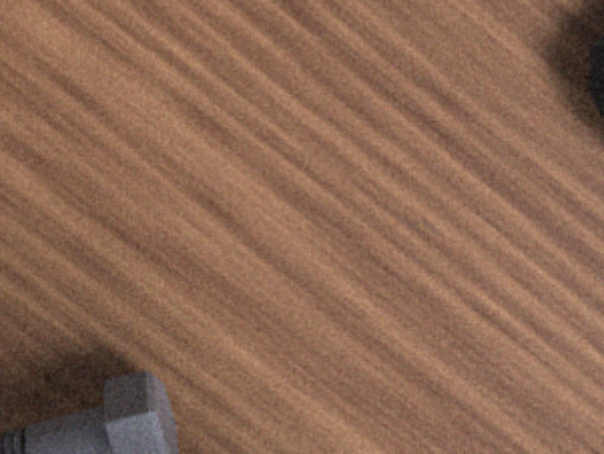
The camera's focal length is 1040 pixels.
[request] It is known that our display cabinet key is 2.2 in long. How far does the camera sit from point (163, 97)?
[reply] 5.3 in
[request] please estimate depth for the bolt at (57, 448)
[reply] 5.2 in
